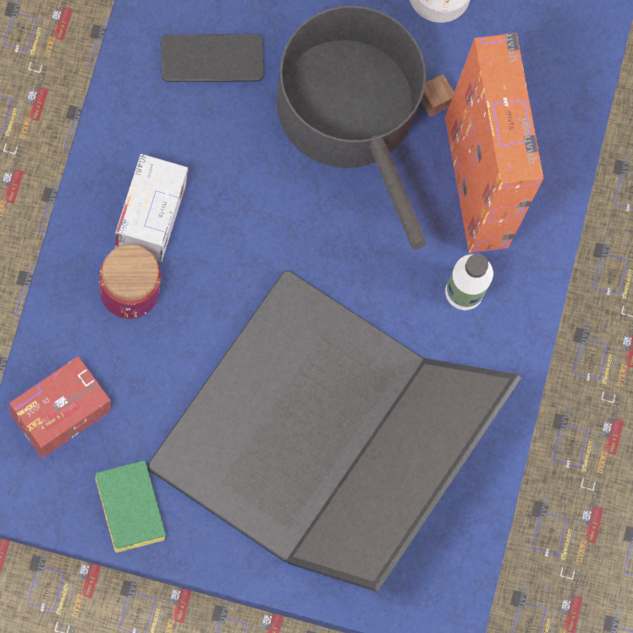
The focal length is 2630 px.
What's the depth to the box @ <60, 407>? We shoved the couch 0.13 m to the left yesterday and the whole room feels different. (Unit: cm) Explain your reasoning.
Physical size ≈ 12.0 cm
Edges: (23, 432), (97, 381)
Apparent size = √((97 - 23)² + (432 - 381)²) = 90 px
Depth = focal length · physical size / apparent size = 2630 · 12.0 / 90 = 350.7 cm
